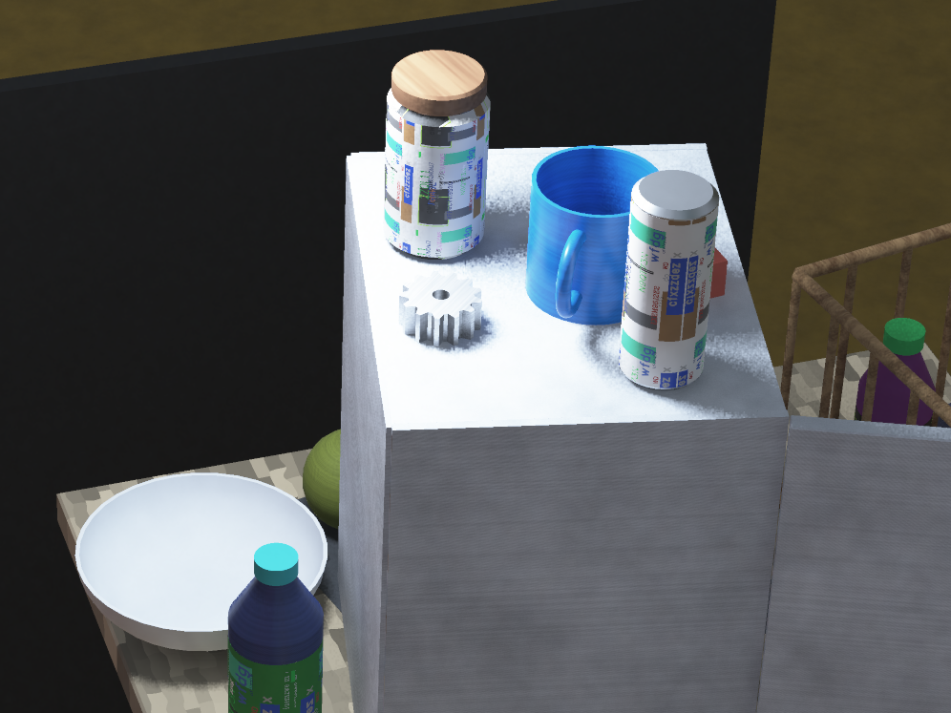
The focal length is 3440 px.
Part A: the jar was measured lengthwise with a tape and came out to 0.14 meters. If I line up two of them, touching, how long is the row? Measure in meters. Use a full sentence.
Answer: That comes to 0.28 meters.
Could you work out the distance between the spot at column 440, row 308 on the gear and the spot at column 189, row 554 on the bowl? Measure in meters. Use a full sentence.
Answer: From the spot at column 440, row 308 on the gear to the spot at column 189, row 554 on the bowl it is 0.49 meters.
